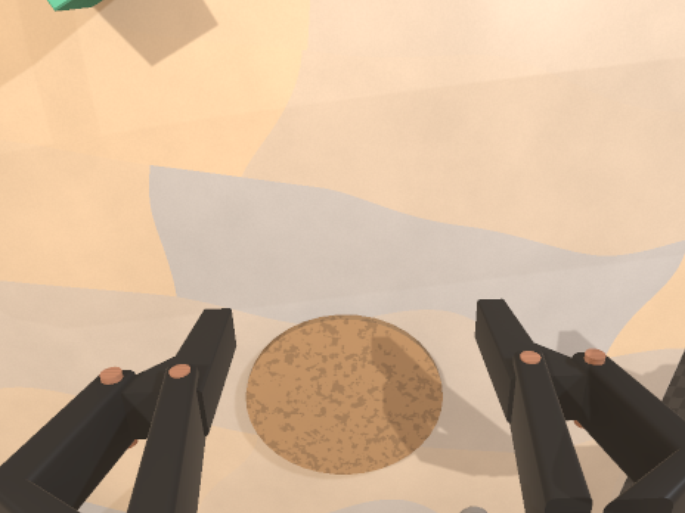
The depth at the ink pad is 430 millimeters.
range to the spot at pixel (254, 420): 271 millimeters.
